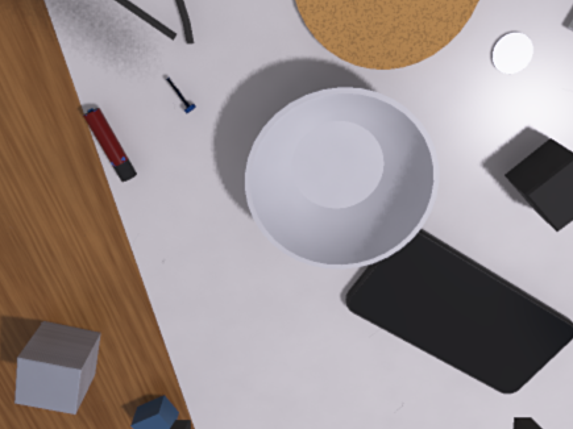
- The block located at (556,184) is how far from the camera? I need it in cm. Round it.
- The camera is 29 cm from the block located at (556,184).
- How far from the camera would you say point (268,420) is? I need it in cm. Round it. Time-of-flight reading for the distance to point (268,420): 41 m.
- It looks closer to 41 cm, so I'd double-check that 41 m.
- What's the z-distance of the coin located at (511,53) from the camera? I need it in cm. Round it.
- 29 cm or so.
